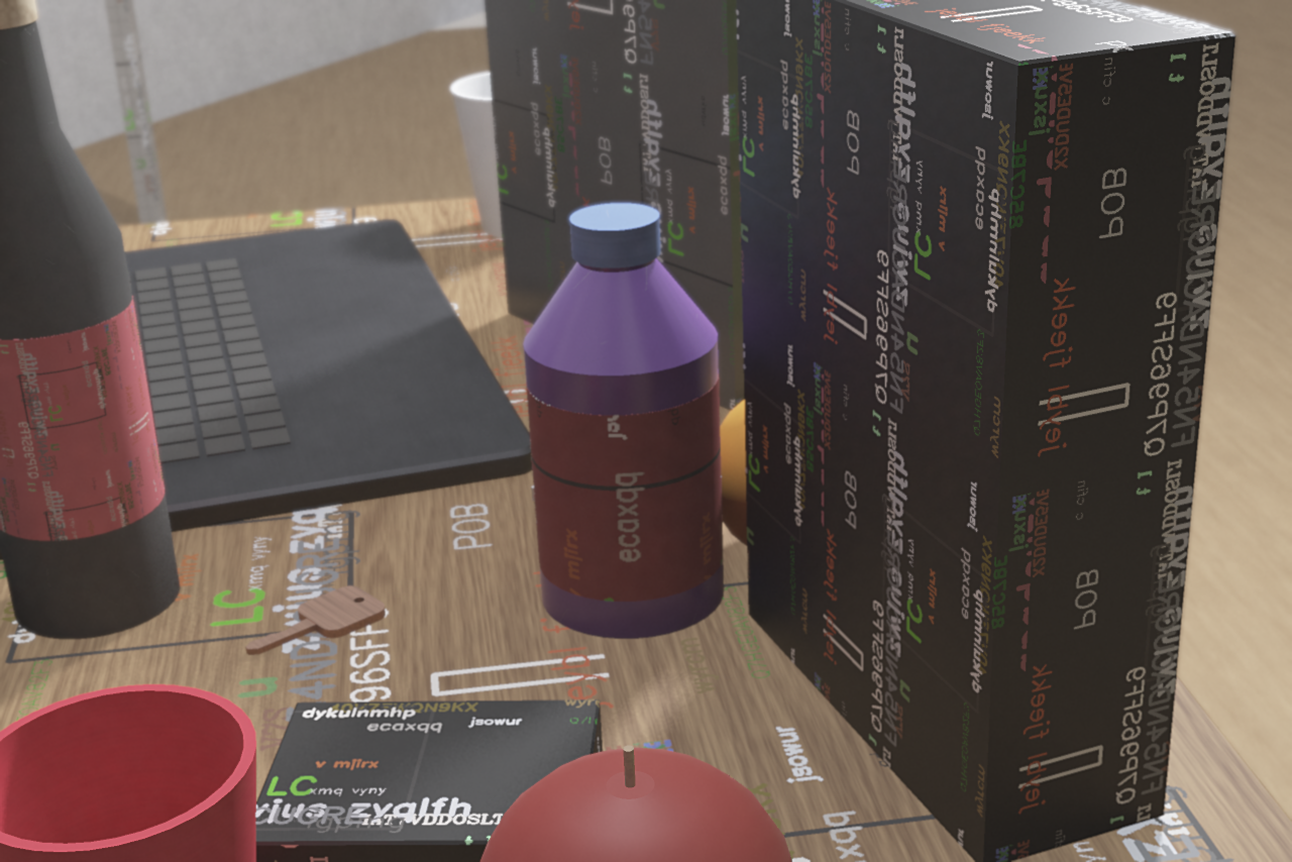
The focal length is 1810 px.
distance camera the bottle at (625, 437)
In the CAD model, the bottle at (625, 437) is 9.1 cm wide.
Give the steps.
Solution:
Physical size = 9.1 cm (from the question)
Opposite edges: (529, 424), (719, 417)
Apparent size = sqrt((719 - 529)^2 + (424 - 417)^2) = 190 px
Distance from the camera = focal length * physical size / apparent size = 1810 * 9.1 / 190 = 86.7 cm
